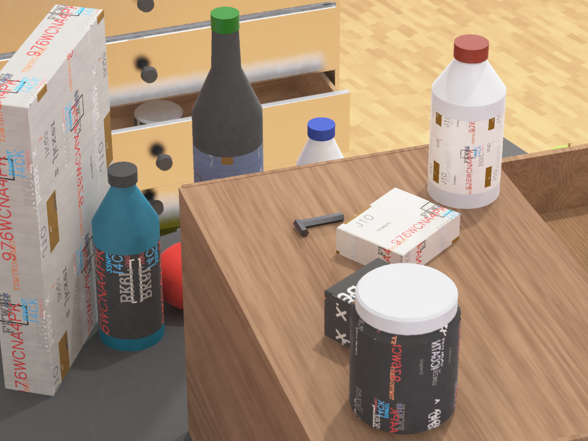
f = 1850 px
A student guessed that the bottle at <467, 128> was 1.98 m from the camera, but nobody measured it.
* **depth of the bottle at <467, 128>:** 1.59 m
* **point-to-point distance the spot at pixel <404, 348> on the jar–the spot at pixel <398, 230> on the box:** 0.25 m
